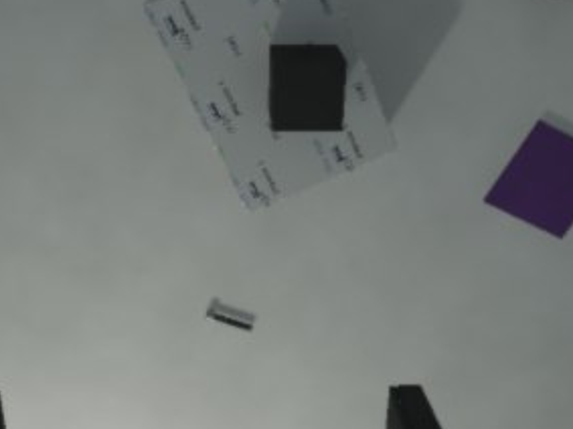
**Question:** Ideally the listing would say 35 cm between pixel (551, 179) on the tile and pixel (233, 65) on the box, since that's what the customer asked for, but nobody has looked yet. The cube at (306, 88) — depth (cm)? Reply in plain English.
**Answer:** The camera is separated from the cube at (306, 88) by 41.7 cm.

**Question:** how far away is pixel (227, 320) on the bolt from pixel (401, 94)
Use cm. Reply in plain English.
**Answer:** Between pixel (227, 320) on the bolt and pixel (401, 94), the distance is 22 cm.

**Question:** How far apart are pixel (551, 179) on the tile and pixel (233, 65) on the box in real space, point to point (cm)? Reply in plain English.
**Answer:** The 3D distance between pixel (551, 179) on the tile and pixel (233, 65) on the box comes to 25.3 cm.

